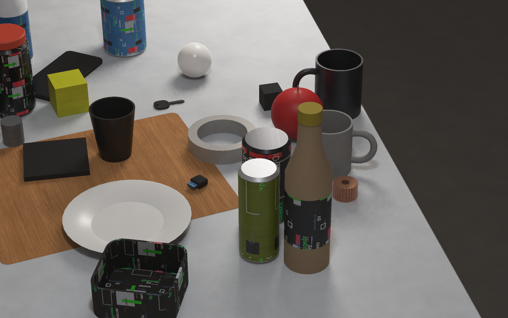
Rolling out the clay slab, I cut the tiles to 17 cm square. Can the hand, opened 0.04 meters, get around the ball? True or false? false
